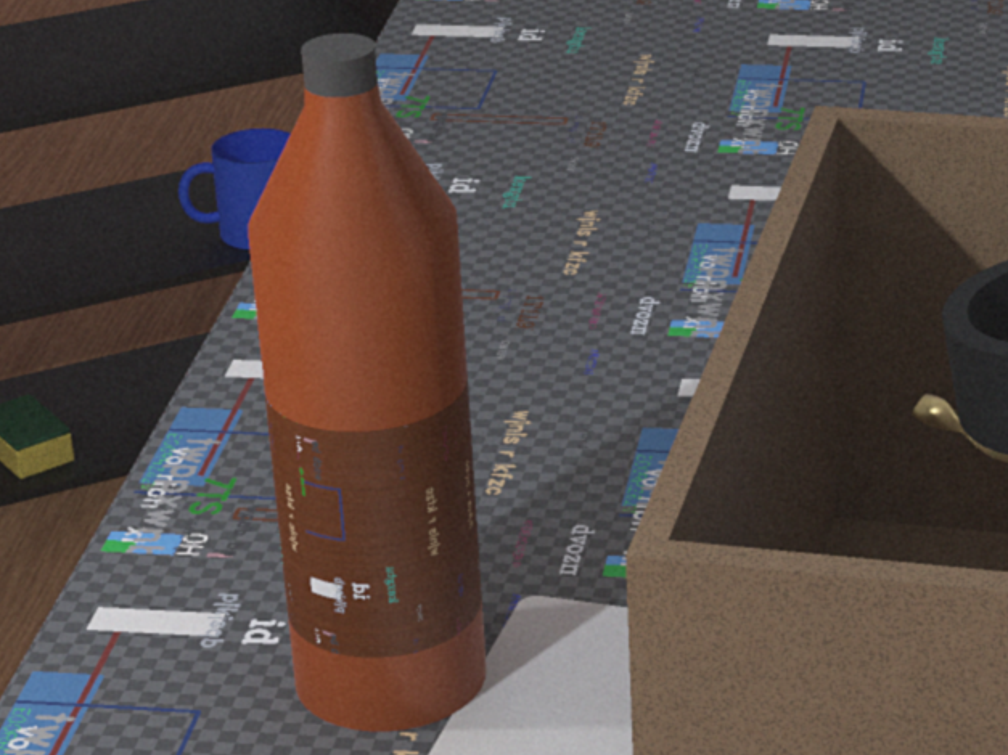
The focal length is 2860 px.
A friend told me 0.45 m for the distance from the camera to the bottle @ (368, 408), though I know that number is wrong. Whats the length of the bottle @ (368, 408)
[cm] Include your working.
Distance from the camera ~ 122.3 cm
Opposite edges: (340, 33), (386, 729)
Span in pixels = sqrt((386 - 340)**2 + (729 - 33)**2) = 698 px
Actual span = distance from the camera * span in pixels / focal length = 122.3 * 698 / 2860 = 29.8 cm
